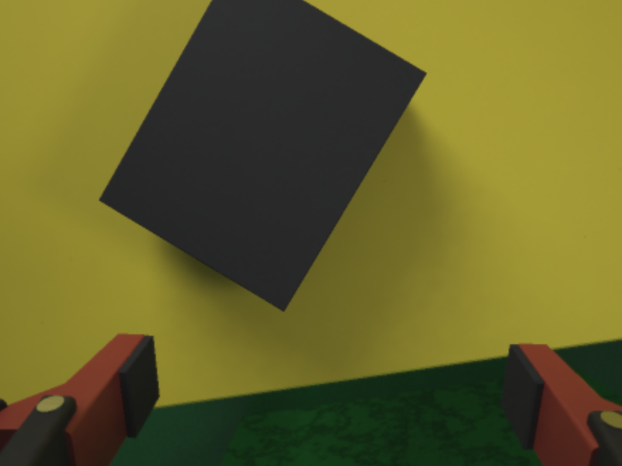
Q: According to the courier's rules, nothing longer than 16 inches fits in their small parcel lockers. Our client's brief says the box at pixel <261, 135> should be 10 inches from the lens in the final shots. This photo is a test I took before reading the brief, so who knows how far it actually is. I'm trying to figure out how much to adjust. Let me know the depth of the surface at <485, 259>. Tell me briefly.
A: The camera depth at the surface at <485, 259> is 11.1 inches.
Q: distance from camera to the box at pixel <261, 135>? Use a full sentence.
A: The z-distance from the camera to the box at pixel <261, 135> is 9 inches.
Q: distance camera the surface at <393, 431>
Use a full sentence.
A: Along the camera's viewing axis, the surface at <393, 431> is 36.2 inches out.
